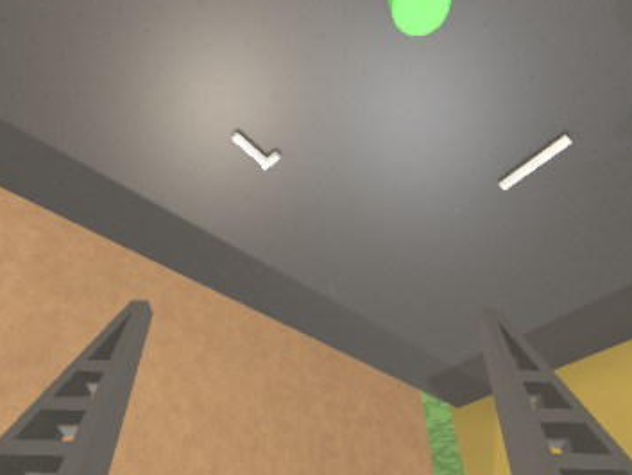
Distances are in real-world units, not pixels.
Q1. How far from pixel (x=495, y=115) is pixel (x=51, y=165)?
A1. 34.8 cm.

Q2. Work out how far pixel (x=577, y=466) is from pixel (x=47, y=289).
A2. 46.9 cm.

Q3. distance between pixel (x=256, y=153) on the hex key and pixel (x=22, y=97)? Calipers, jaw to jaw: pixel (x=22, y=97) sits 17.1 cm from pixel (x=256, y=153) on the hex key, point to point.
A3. 17.1 cm.

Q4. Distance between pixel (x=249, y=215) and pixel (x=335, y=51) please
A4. 16.2 cm.

